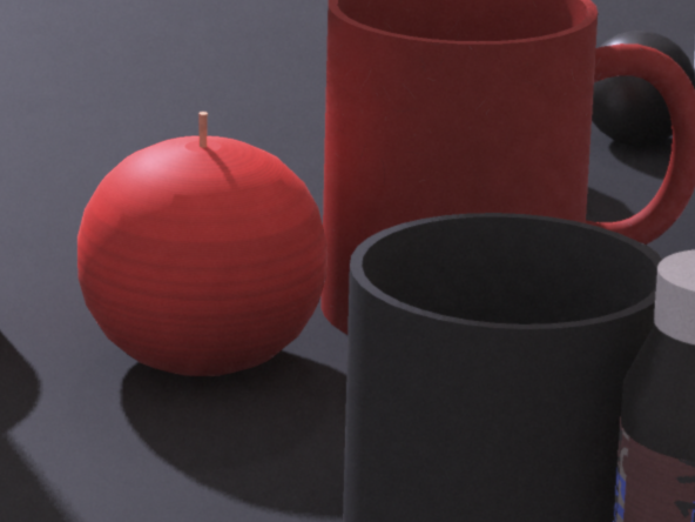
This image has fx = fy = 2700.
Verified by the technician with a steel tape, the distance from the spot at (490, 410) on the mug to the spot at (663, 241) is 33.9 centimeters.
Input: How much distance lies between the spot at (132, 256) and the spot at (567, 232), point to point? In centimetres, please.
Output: 15.8 centimeters
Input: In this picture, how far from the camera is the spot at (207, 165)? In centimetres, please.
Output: 92.2 centimeters
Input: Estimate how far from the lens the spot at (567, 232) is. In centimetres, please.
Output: 84.1 centimeters
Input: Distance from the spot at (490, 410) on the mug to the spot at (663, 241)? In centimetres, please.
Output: 33.9 centimeters
